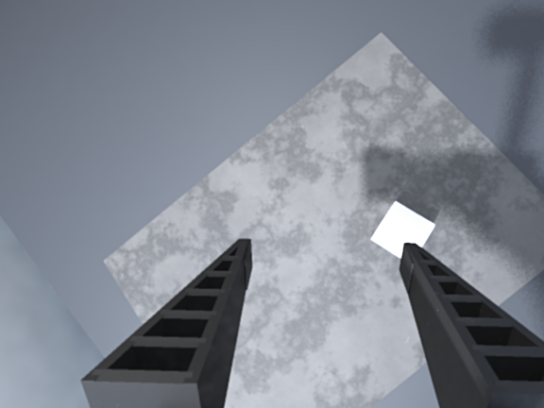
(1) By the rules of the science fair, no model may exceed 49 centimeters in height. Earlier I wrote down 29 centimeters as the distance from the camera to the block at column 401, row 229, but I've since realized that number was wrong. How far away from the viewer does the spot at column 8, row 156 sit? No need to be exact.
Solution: approx. 53 centimeters
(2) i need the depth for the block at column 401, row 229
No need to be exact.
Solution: approx. 35 centimeters
